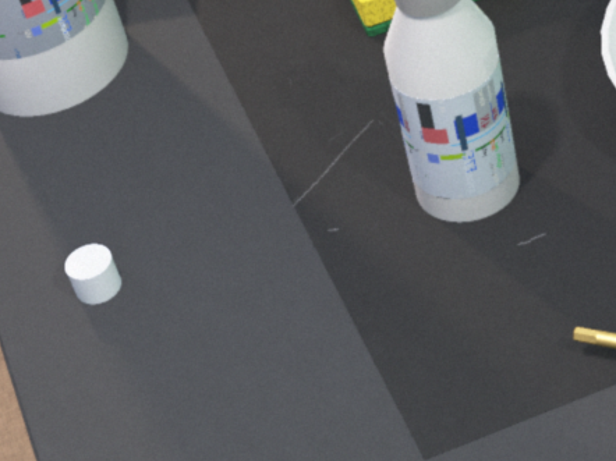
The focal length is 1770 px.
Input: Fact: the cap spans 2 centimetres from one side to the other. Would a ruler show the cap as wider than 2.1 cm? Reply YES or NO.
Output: NO
